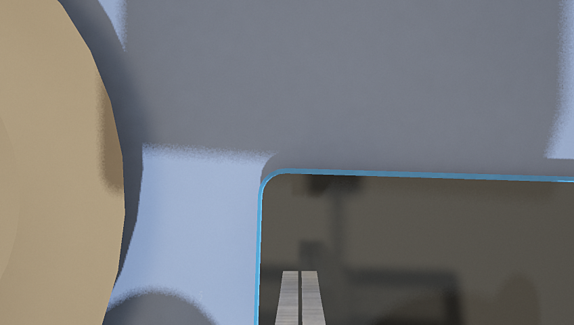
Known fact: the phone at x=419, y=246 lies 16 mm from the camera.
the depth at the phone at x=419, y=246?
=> Roughly 15.6 cm. The 16 mm figure must have the wrong number or unit.
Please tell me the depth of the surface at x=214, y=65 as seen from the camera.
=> 17.5 cm.
